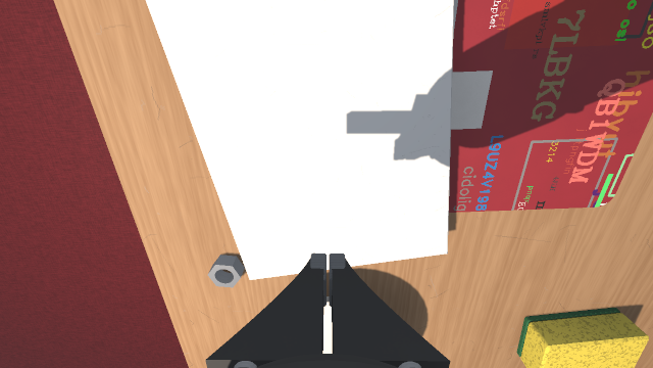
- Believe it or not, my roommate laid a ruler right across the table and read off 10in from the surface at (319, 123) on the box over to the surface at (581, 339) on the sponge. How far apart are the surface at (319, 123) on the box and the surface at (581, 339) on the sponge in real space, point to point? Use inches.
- 10in
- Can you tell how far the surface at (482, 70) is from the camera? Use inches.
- About 6in
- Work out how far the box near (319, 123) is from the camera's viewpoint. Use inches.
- About 5.6in
